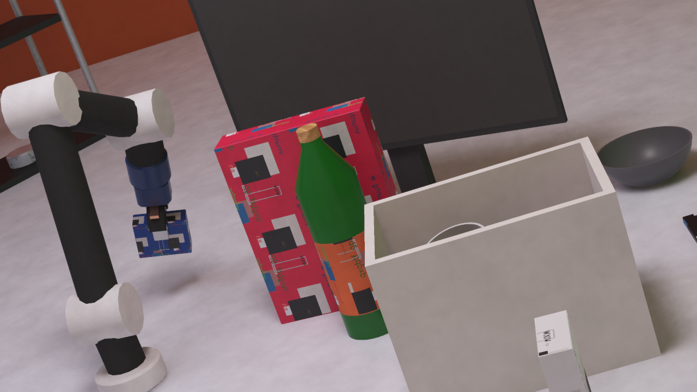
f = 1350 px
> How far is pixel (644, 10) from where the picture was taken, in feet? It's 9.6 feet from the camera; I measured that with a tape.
The depth of pixel (644, 10) is 9.6 feet.
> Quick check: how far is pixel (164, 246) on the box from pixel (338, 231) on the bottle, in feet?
The direct distance between pixel (164, 246) on the box and pixel (338, 231) on the bottle works out to 1.6 feet.
